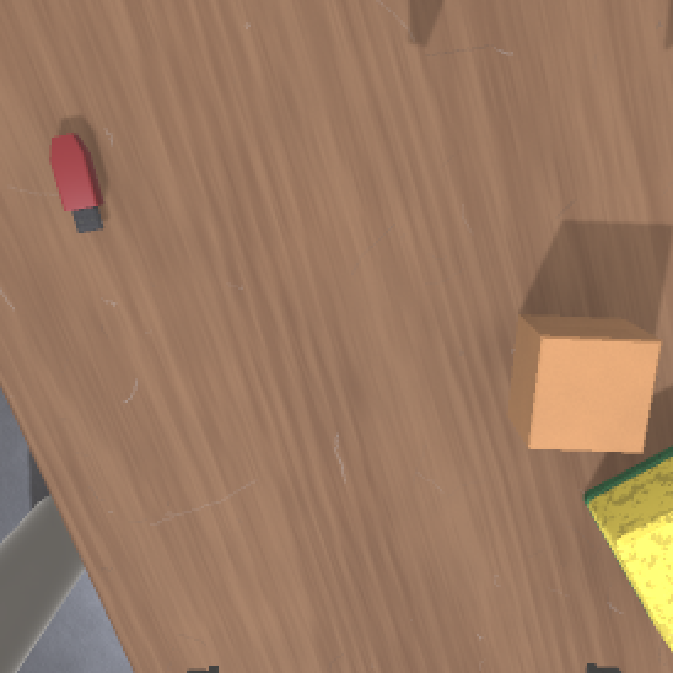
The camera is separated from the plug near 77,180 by 0.241 metres.
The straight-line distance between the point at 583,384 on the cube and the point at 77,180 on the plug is 0.161 metres.
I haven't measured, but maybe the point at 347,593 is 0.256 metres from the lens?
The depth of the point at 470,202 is 0.248 metres.
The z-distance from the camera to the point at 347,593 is 0.276 metres.
